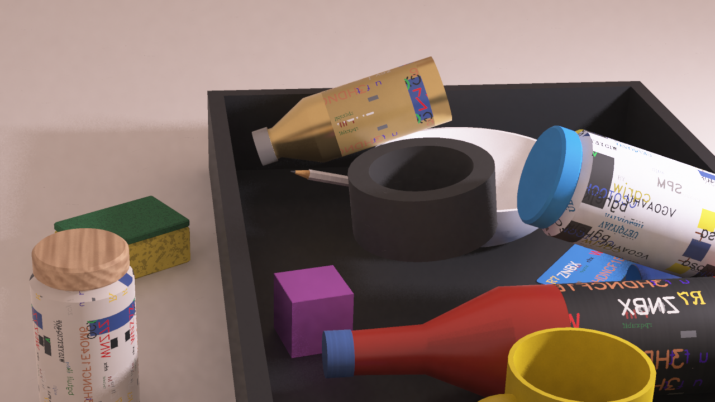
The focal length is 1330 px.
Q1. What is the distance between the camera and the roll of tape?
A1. 91.4cm

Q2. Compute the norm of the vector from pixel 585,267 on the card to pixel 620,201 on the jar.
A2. 19.3cm

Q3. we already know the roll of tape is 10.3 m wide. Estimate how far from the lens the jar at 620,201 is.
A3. 85.6cm

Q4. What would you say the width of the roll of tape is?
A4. It looks closer to 10.3cm, so I'd double-check that 10.3 m.

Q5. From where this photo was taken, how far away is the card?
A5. 104.1cm

